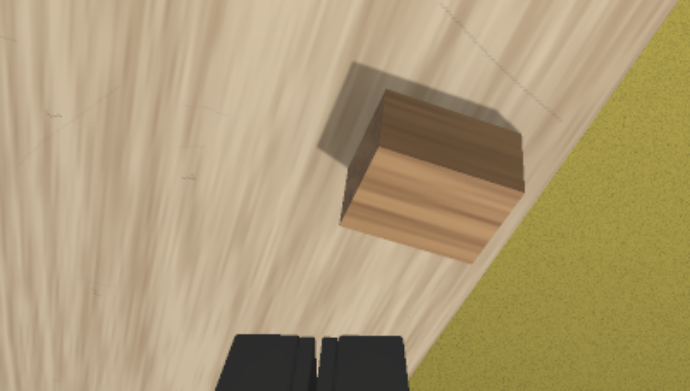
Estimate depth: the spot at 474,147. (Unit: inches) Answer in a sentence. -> The camera sees the spot at 474,147 at a depth of 7.4in.
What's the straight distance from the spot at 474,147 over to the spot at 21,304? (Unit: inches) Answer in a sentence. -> Taking depth into account, the spot at 474,147 and the spot at 21,304 are 6.9in apart.
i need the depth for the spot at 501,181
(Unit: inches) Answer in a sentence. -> Seen from the camera, the spot at 501,181 lies at a depth of 7.2in.
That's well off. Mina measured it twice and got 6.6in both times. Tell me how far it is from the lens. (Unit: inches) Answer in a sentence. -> The scene depth at the spot at 501,181 is 6.6in.
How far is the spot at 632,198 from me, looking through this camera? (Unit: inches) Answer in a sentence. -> In camera coordinates, the spot at 632,198 has a depth of 47.4in.
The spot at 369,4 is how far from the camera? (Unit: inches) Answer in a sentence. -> The spot at 369,4 sits 6.3in from the camera.
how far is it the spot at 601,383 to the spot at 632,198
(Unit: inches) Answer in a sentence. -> The segment joining the spot at 601,383 and the spot at 632,198 has a length of 22in.
